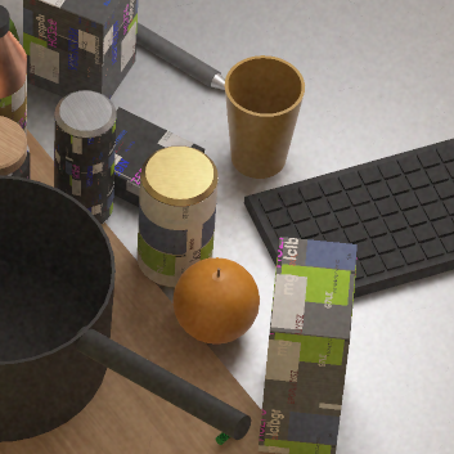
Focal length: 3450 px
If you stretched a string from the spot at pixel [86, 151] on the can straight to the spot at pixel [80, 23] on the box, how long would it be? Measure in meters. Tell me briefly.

I get 0.15 m.

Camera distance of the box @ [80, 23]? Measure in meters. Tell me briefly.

Around 3.06 m.

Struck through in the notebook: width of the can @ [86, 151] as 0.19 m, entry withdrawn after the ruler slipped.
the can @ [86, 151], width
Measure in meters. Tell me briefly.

Something like 0.05 m.

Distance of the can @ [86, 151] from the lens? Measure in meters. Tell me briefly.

It's about 2.96 m away.

